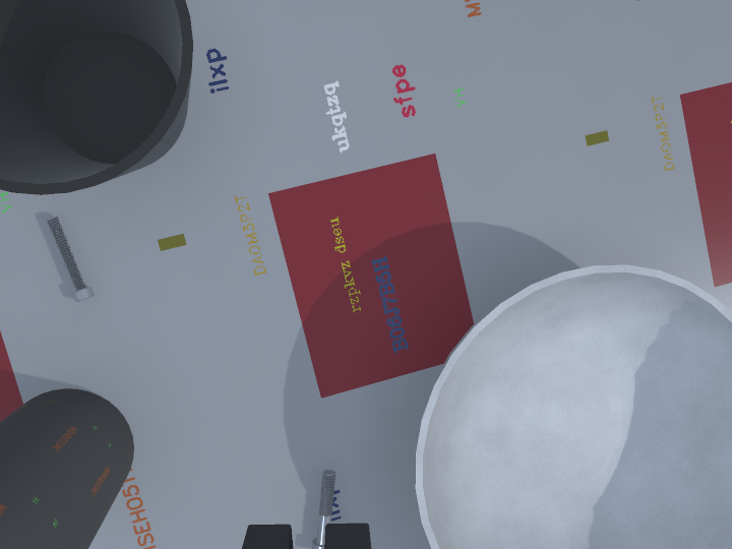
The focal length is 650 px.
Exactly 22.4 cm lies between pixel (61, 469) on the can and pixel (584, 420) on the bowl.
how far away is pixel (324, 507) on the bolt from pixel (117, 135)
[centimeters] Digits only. 18.2
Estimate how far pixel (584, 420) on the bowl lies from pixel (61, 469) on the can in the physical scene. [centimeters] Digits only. 22.4
